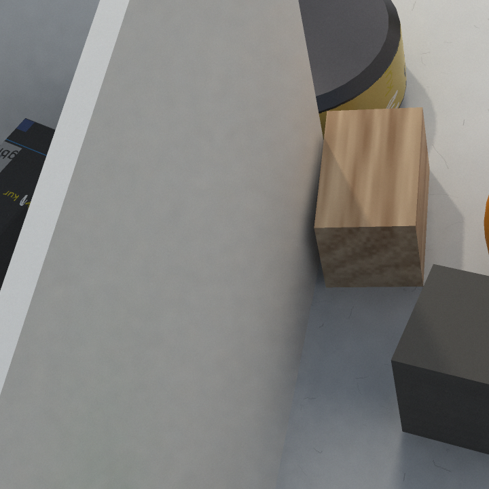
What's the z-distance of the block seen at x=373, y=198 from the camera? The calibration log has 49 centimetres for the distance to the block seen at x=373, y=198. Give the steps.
Depth = 49.0 cm (as stated)
So the depth is 49.0 cm.
